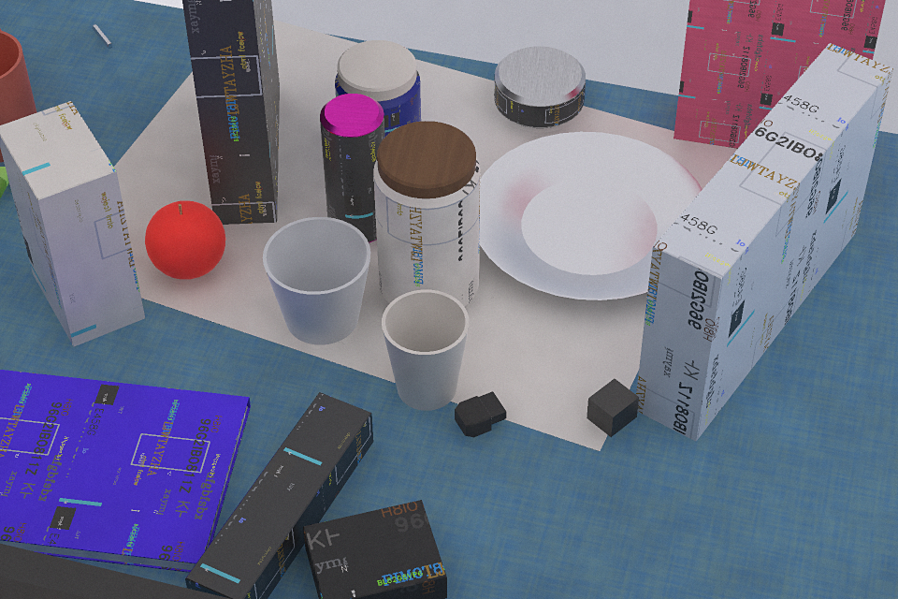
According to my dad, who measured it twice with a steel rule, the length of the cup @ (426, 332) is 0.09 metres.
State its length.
0.09 metres
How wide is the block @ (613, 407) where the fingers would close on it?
0.04 metres
